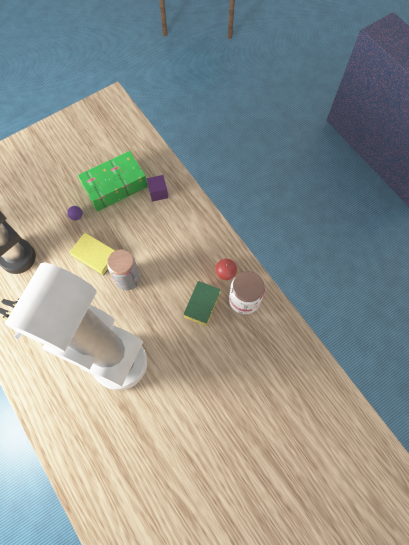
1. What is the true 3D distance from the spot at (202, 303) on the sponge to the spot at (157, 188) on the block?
36.7 centimeters
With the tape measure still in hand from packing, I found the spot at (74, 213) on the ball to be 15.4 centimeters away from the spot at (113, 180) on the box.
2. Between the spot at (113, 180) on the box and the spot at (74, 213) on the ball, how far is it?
15.4 centimeters
